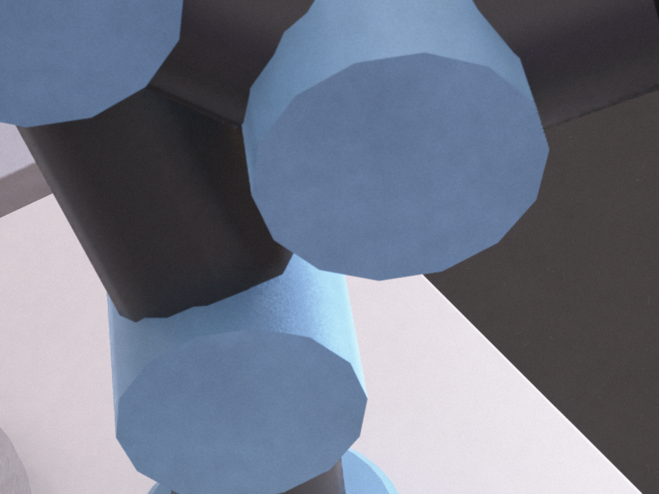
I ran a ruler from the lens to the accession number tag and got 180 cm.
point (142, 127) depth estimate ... 55.5 cm
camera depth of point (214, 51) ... 52.1 cm
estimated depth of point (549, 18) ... 52.2 cm
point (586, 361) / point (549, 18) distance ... 147.8 cm
